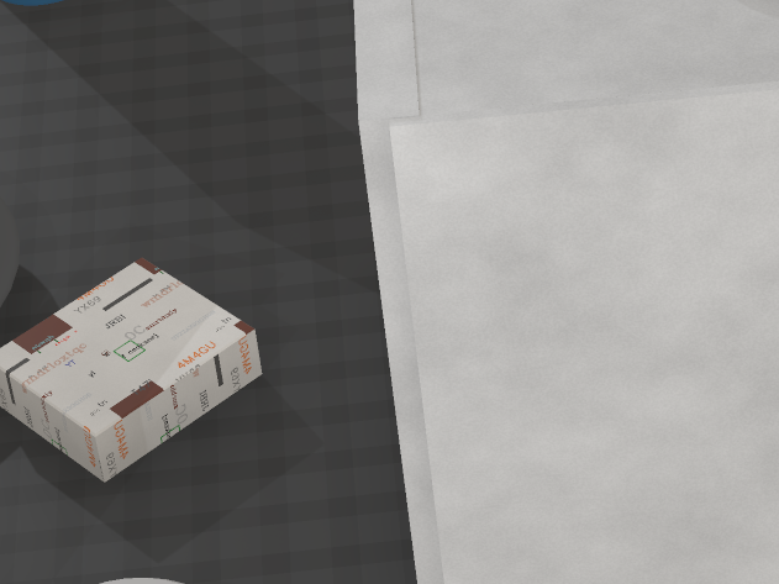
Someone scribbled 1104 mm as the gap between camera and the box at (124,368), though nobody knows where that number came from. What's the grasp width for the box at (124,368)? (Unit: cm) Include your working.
Distance ~ 113.9 cm
Endpoints: (32, 429), (213, 304)
Apparent size = sqrt((213 - 32)**2 + (429 - 304)**2) = 220 px
Focal length ~ 2780 px
Real size = distance * apparent size / focal length = 113.9 * 220 / 2780 = 9.0 cm
